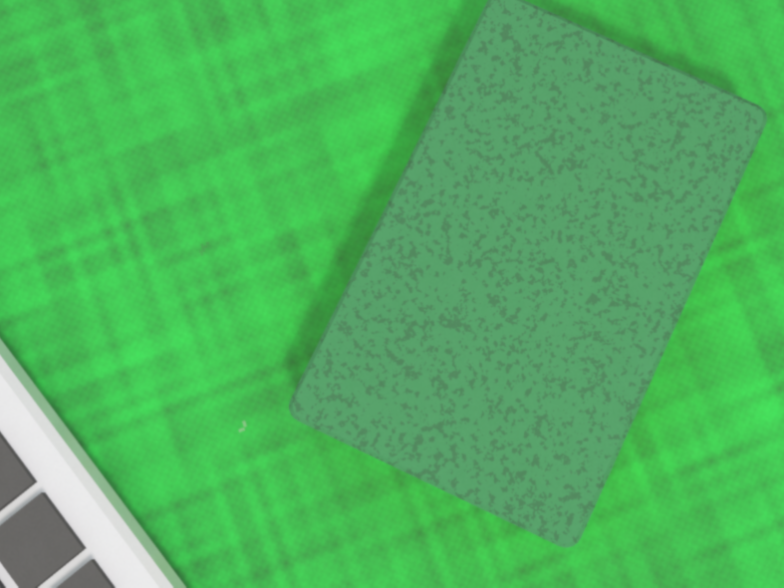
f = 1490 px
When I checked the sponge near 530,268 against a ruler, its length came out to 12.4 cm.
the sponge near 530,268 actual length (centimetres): 12.4
